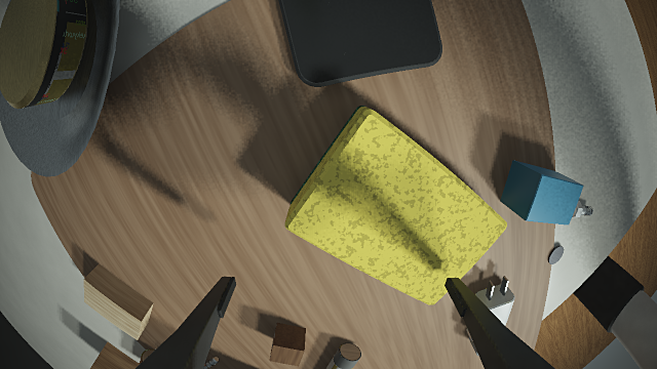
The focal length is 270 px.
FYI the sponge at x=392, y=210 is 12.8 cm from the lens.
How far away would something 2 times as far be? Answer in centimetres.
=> 25.6
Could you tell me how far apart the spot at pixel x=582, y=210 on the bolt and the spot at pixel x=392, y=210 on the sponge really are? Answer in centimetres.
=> 17.4
